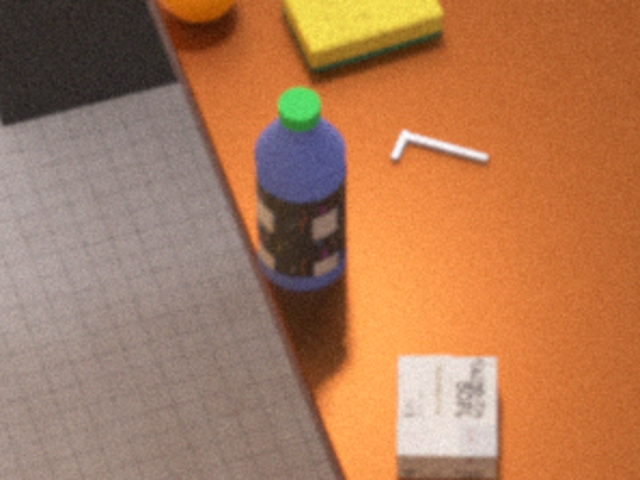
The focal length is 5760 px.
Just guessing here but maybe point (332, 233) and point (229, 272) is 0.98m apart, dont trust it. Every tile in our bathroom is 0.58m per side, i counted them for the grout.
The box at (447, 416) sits 4.08m from the camera.
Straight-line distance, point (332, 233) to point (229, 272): 1.06m.
